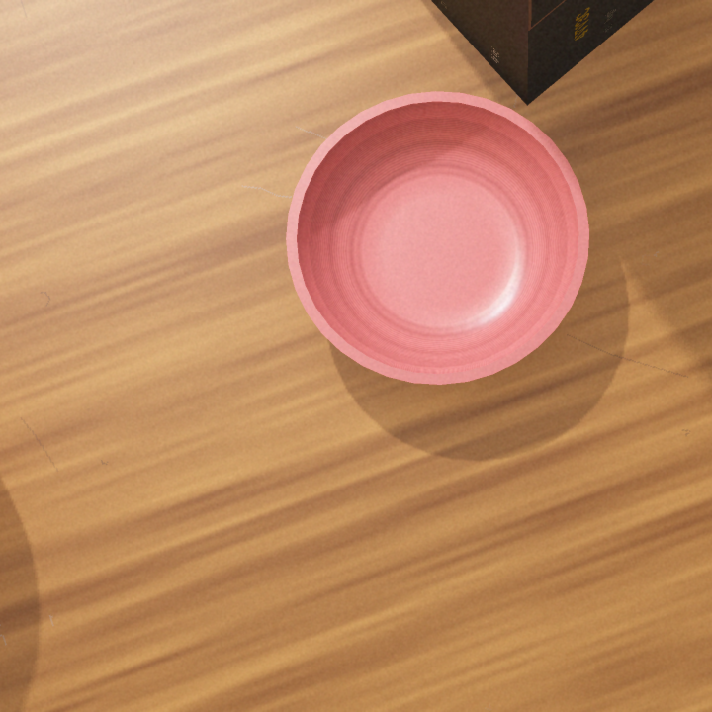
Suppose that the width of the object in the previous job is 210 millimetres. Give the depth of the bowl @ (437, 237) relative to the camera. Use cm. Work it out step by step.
True size ≈ 8.5 cm
Endpoints: (332, 343), (542, 132)
Apparent size = √((542 - 332)² + (343 - 132)²) = 298 px
Focal length ≈ 2280 px
Depth = focal length · true size / apparent size = 2280 · 8.5 / 298 = 65.0 cm
